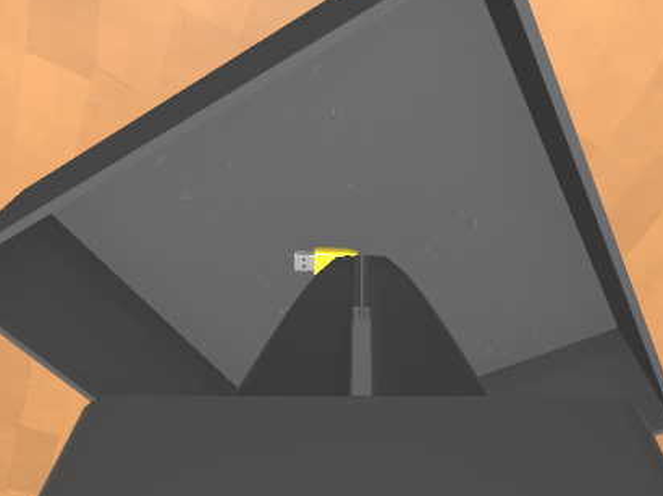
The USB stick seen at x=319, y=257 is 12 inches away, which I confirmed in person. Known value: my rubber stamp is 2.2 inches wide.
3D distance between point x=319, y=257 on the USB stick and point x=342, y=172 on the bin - 2.2 inches
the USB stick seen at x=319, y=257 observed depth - 12 inches
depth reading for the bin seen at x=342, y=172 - 11 inches
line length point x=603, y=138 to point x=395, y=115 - 4.4 inches
